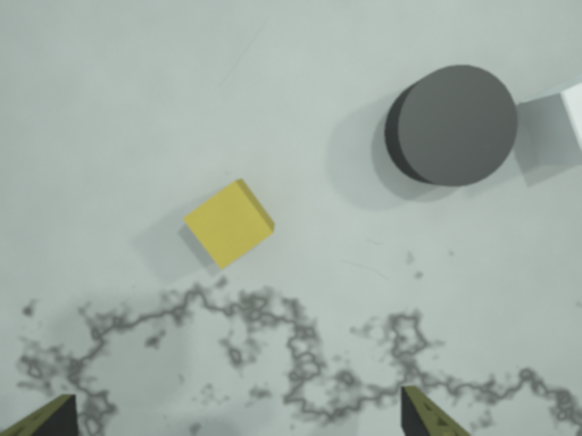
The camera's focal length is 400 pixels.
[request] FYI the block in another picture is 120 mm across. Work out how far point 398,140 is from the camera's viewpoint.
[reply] Looks like 131 mm.
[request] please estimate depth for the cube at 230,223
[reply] Close to 131 mm.
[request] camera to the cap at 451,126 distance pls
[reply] Estimated at 130 mm.
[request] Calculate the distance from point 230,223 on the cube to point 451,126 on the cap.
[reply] I get 79 mm.
